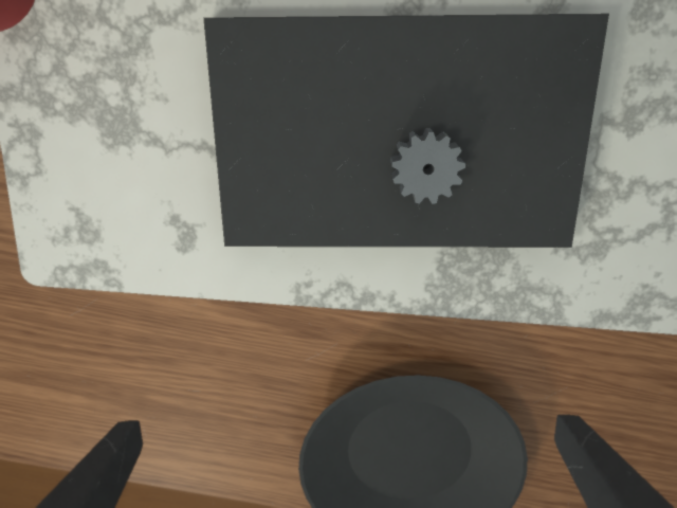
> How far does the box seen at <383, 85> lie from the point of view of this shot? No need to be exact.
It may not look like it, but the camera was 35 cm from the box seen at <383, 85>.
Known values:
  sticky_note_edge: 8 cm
35 cm
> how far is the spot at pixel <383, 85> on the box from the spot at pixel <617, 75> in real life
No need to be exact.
16 cm
